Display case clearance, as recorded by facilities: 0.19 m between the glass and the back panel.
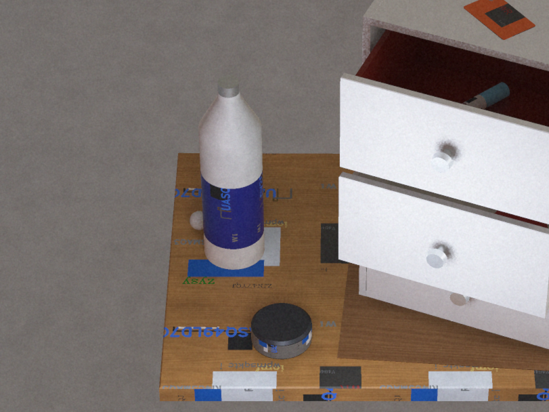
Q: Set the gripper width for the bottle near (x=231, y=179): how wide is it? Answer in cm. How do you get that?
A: Depth: about 313.6 cm
Edges: (200, 173), (261, 171)
Size in pixels = sqrt((261 - 200)^2 + (173 - 171)^2) = 61 px
Focal length: about 2230 px
Real size = depth * size in pixels / focal length = 313.6 * 61 / 2230 = 8.6 cm
